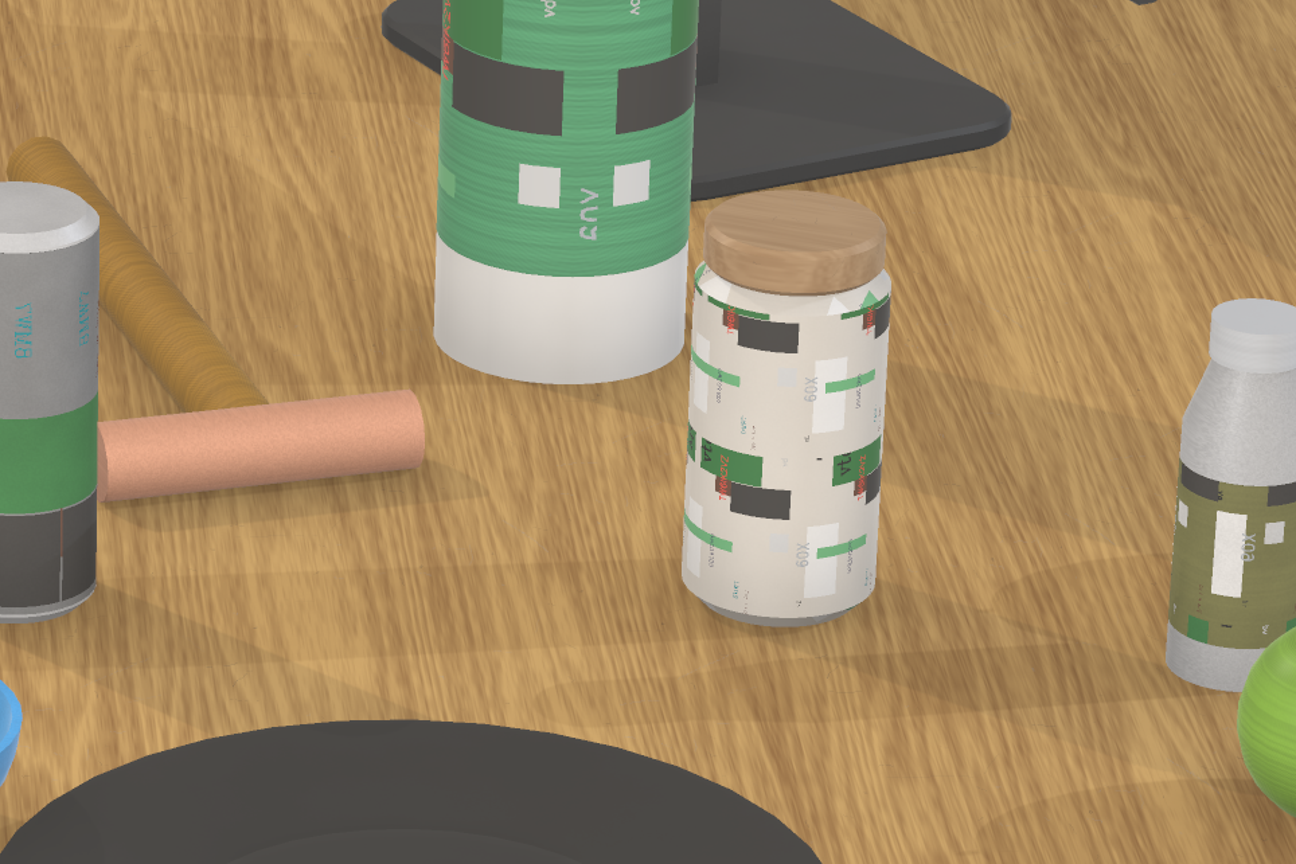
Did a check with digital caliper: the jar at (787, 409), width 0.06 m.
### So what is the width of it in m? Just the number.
0.06

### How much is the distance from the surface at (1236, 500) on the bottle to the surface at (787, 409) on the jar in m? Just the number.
0.14

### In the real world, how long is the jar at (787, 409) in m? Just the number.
0.13

